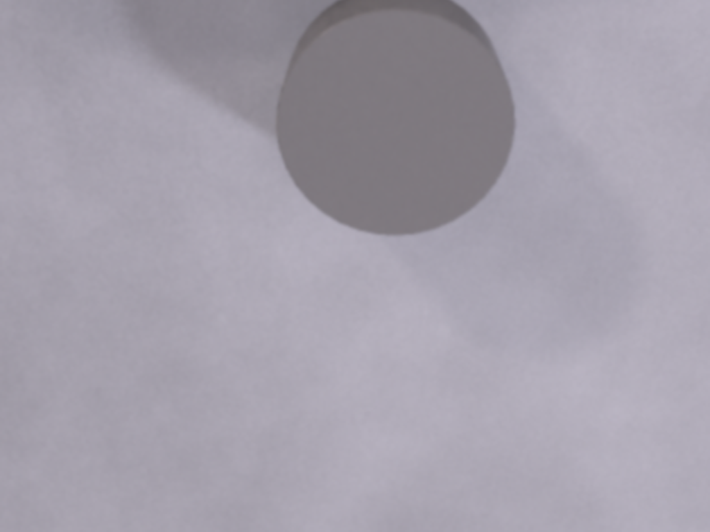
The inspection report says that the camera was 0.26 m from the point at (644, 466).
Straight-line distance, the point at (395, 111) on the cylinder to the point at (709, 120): 0.072 m.
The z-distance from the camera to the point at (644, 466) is 0.26 m.
